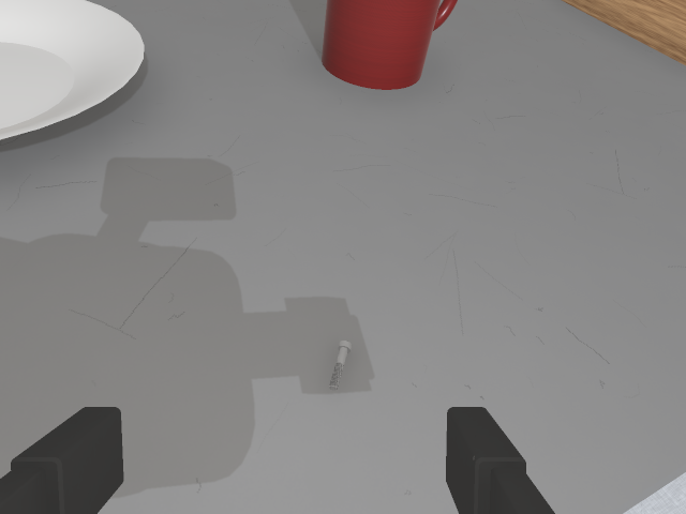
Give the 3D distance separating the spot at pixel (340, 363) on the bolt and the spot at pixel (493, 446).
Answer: 0.082 meters
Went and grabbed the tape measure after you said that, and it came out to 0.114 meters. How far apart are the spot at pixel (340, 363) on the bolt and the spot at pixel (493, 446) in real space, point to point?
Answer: 0.114 meters
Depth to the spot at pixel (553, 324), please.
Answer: 0.258 meters
